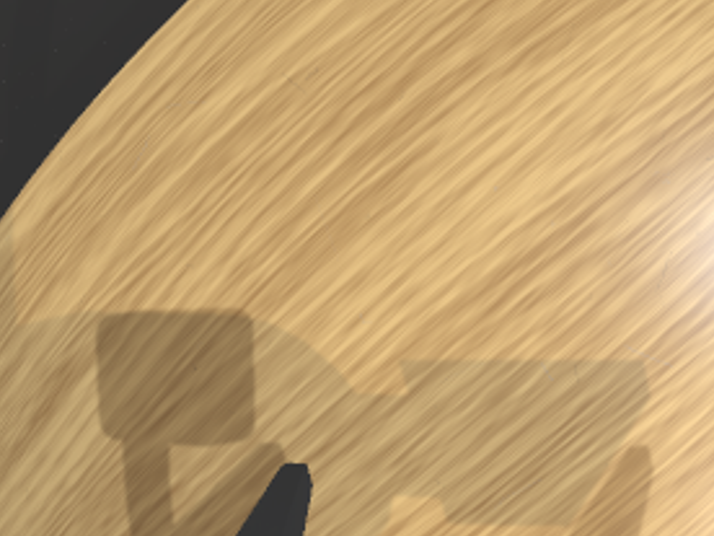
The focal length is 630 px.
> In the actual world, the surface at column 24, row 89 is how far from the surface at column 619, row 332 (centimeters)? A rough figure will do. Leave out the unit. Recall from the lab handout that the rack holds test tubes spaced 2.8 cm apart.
49
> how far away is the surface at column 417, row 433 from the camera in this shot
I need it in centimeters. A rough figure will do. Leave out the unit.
17
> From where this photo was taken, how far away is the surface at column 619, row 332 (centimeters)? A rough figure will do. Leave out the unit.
16
